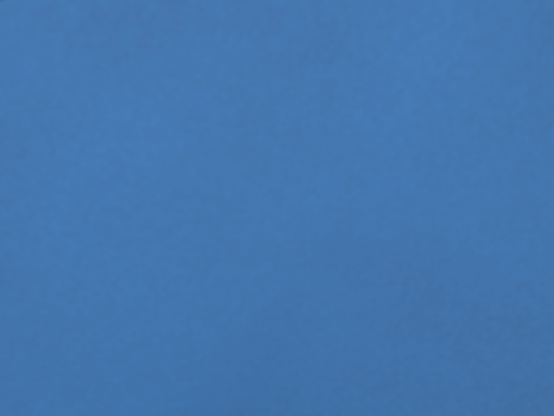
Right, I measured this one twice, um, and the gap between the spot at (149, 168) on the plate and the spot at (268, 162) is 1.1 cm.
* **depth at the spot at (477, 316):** 9.1 cm.
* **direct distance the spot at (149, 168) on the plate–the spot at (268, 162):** 1.1 cm.
